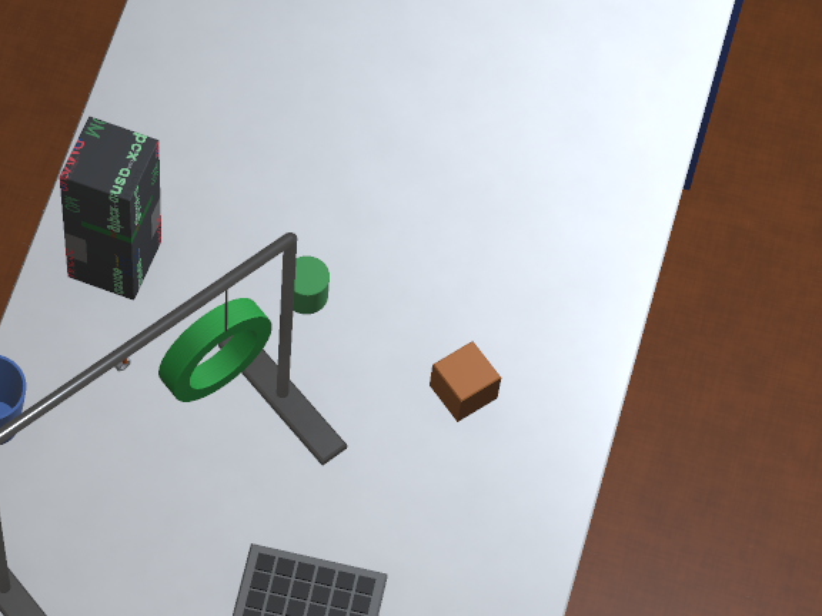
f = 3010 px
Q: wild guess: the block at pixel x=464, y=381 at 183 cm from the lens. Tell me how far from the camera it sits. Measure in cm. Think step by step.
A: True size ≈ 5.8 cm
Edges: (438, 397), (491, 365)
Apparent size = √((491 - 438)² + (397 - 365)²) = 62 px
Distance from the camera = focal length · true size / apparent size = 3010 · 5.8 / 62 = 281.6 cm
